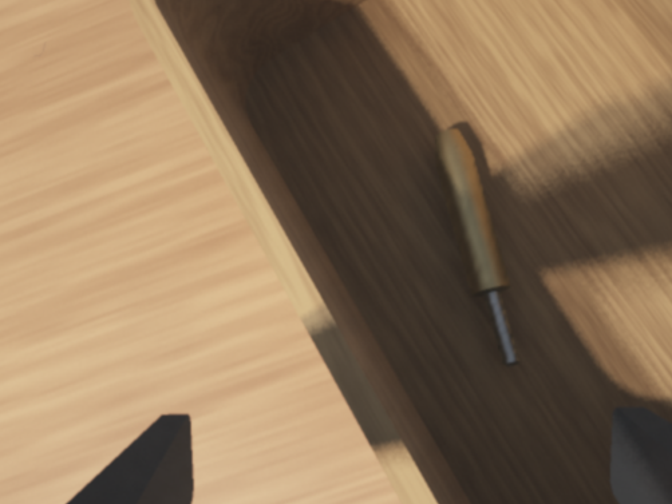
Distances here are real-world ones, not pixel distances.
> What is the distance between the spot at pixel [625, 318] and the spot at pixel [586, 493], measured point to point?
My estimate is 4.1 centimeters.
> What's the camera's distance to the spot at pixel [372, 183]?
20.5 centimeters from the camera.
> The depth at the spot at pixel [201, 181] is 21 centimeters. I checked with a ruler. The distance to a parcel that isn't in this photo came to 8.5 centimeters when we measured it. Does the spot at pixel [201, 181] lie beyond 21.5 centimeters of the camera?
No
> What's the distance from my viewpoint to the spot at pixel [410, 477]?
The depth is 12.1 centimeters.
